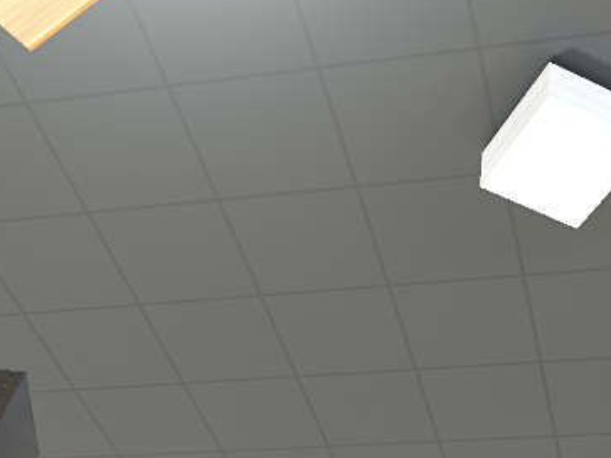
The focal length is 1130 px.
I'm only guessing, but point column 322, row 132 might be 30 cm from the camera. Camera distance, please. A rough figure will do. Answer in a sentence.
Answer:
The depth is 24 cm.
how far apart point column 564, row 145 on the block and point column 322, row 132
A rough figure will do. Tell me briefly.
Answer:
About 5 cm.
